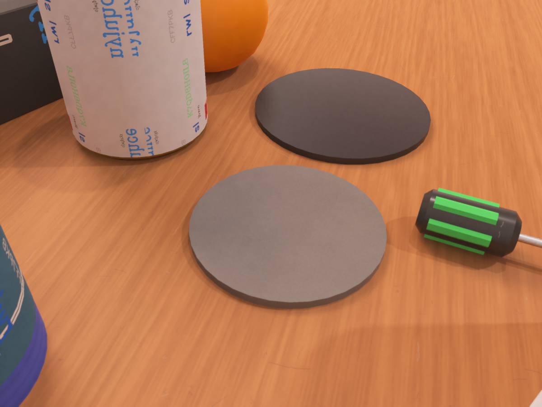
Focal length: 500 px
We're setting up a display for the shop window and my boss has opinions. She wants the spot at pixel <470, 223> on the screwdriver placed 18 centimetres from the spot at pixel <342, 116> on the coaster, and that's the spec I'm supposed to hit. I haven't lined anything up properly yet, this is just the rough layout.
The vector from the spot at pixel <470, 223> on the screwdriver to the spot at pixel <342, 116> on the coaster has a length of 11.2 centimetres.
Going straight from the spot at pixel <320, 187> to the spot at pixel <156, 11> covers 10.7 centimetres.
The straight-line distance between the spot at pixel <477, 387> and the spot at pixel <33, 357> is 14.8 centimetres.
